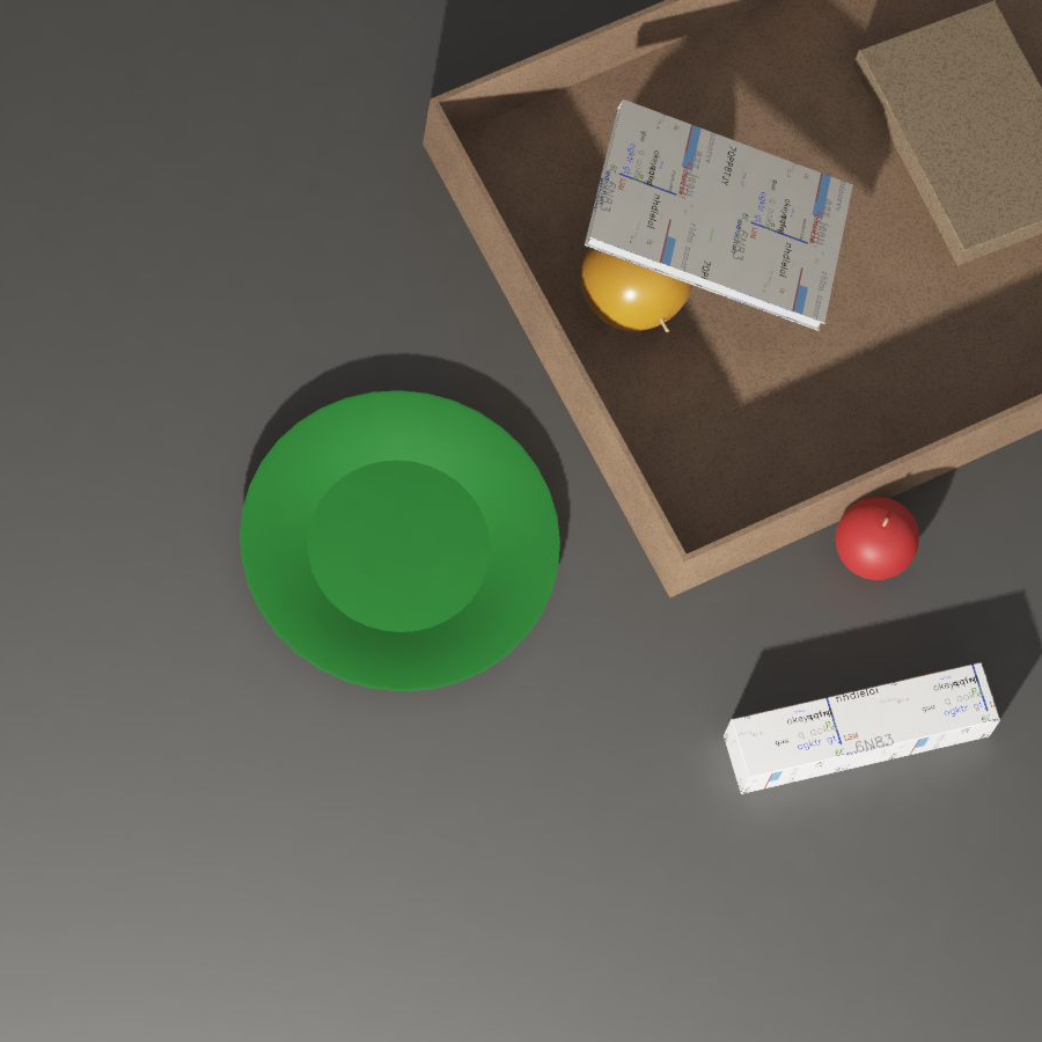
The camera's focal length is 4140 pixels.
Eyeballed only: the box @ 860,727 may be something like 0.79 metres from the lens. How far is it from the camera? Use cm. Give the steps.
Real size ~ 5.2 cm
Endpoints: (853, 691), (870, 763)
Apparent size = sqrt((870 - 853)**2 + (763 - 691)**2) = 74 px
Distance from the camera = focal length * real size / apparent size = 4140 * 5.2 / 74 = 290.9 cm
